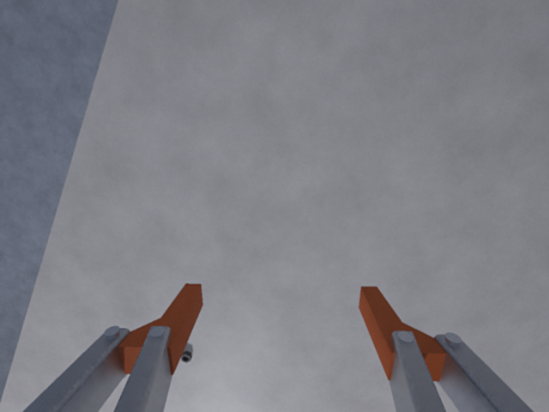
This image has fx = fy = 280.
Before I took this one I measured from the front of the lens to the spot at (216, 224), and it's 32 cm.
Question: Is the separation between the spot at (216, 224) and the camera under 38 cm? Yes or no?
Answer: yes

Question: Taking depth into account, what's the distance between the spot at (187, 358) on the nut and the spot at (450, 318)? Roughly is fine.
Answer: roughly 34 cm

